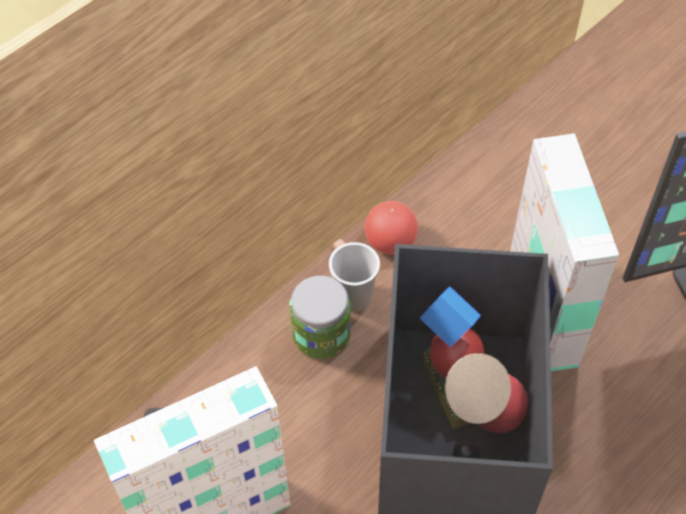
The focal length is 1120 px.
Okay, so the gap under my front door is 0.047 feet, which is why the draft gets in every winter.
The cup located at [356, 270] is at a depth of 5.5 feet.
